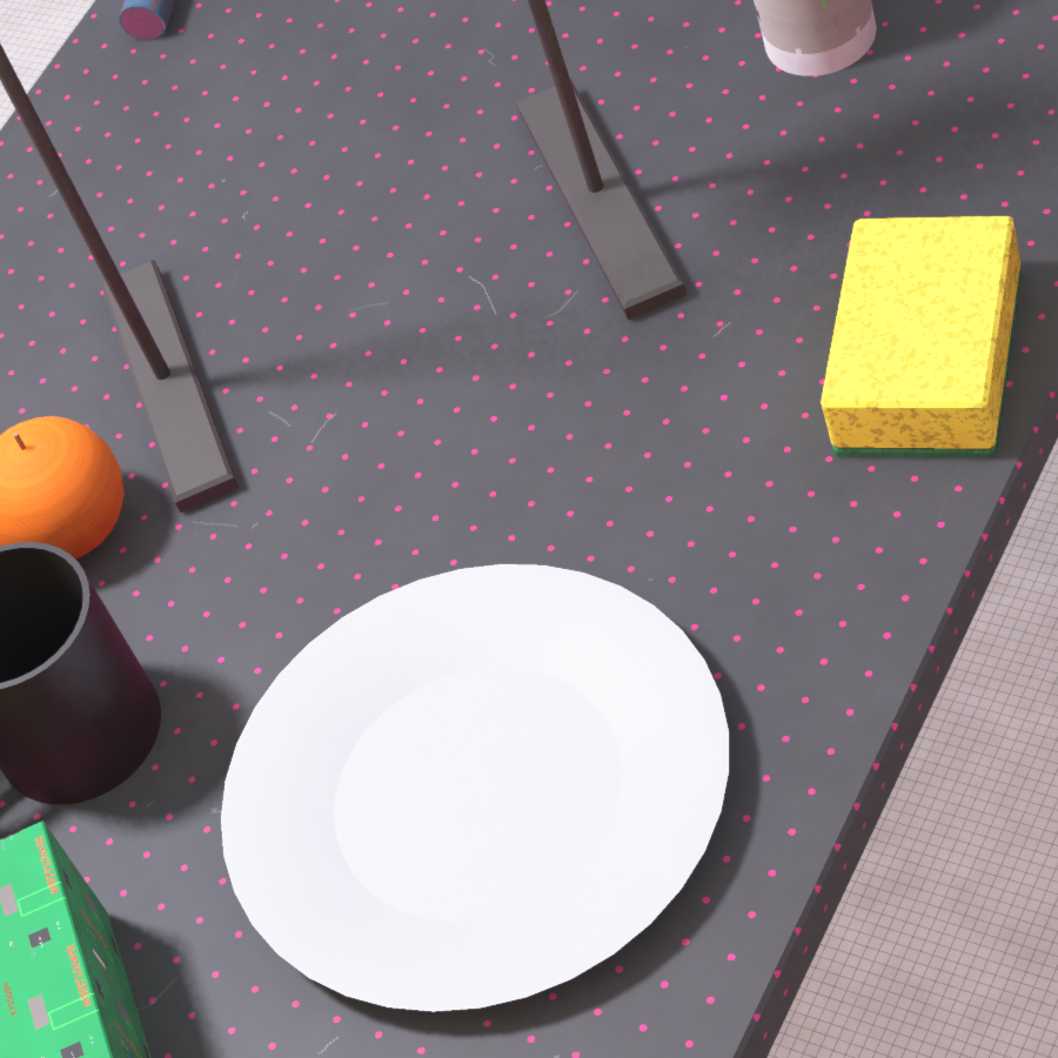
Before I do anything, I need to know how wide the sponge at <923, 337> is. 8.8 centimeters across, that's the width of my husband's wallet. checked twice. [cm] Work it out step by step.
Depth ≈ 123.6 cm
Edge pixels: (836, 324), (1011, 348)
Span in the image = √((1011 − 836)² + (348 − 324)²) = 177 px
Focal length ≈ 2850 px
Actual span = depth × span in the image / focal length = 123.6 × 177 / 2850 = 7.7 cm
